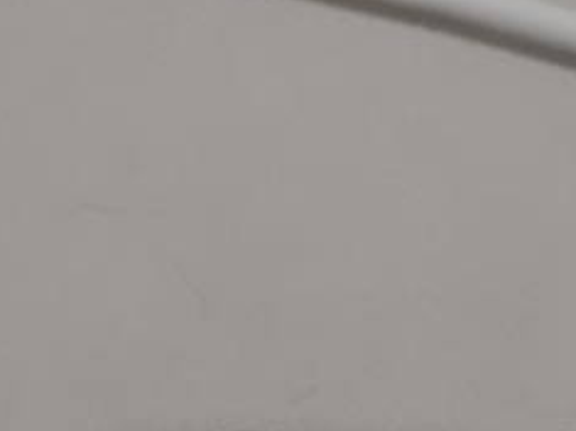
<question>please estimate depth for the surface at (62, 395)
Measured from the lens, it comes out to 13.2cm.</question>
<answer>In camera coordinates, the surface at (62, 395) has a depth of 13.2cm.</answer>
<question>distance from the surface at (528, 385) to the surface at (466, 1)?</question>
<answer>The 3D distance between the surface at (528, 385) and the surface at (466, 1) comes to 6cm.</answer>
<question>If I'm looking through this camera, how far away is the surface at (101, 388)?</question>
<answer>The surface at (101, 388) has a depth from the camera of 13.1cm.</answer>
